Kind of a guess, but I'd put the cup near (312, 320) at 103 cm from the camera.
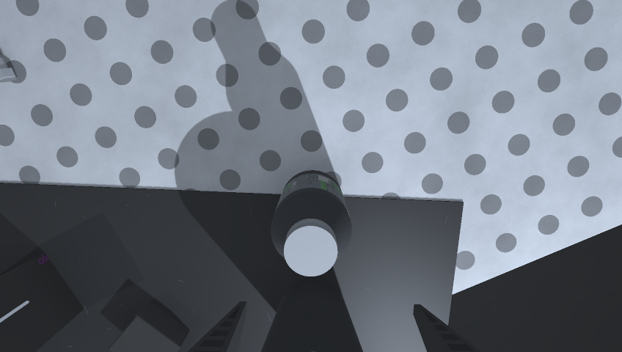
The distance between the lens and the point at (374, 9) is 28 cm.
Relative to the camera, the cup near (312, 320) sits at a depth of 24 cm.
